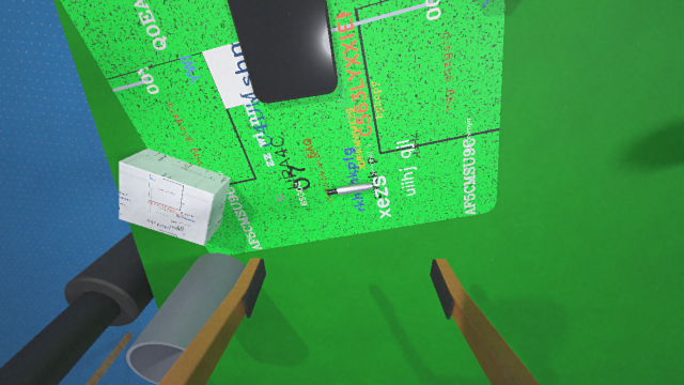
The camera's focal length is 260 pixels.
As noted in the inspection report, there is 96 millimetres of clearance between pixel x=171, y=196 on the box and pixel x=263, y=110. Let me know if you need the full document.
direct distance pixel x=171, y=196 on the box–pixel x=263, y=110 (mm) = 96
